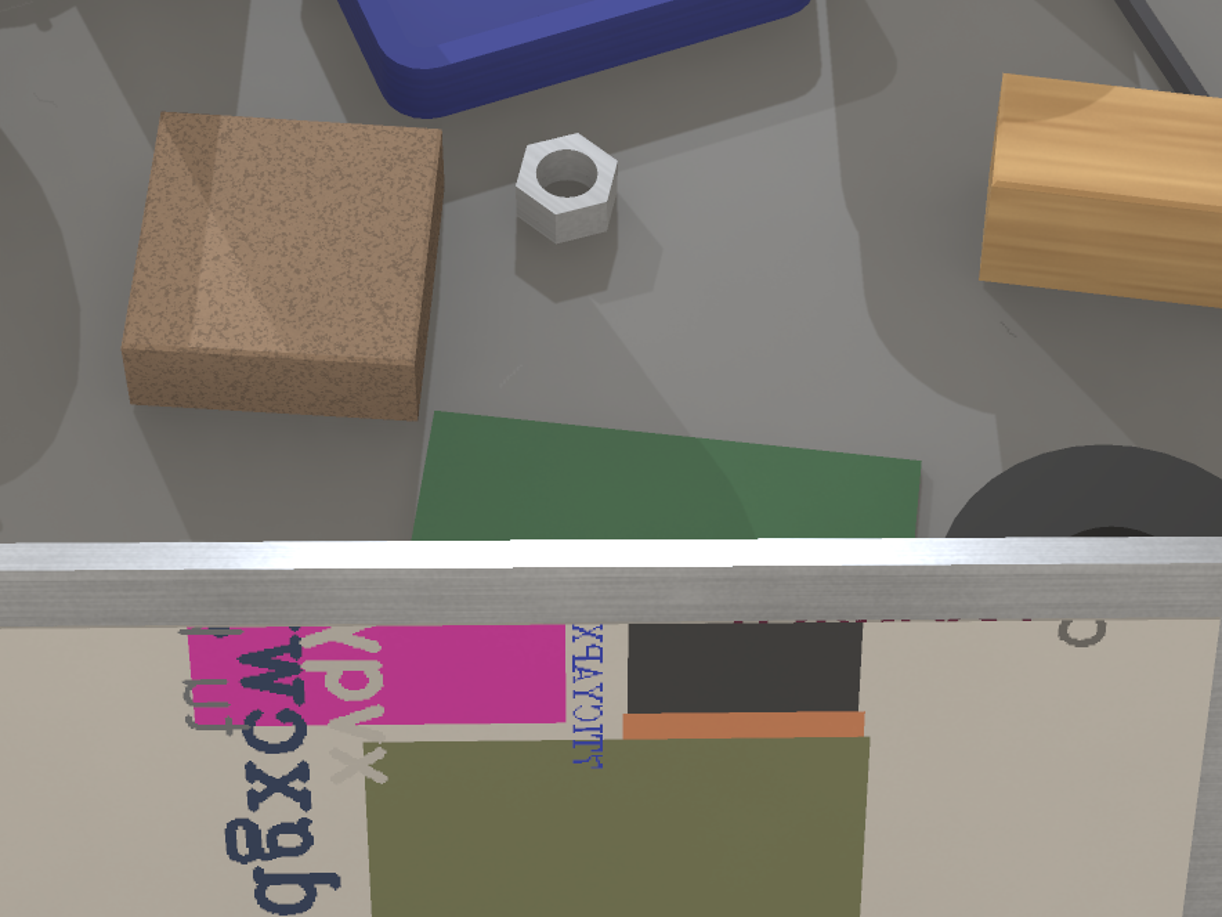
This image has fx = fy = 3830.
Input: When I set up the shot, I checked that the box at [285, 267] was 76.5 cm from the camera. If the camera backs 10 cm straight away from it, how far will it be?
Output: 86.5 cm
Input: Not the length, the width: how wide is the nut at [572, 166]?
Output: 2.1 cm
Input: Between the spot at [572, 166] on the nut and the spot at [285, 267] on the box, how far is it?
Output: 7.1 cm
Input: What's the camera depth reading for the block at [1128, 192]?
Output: 77.7 cm
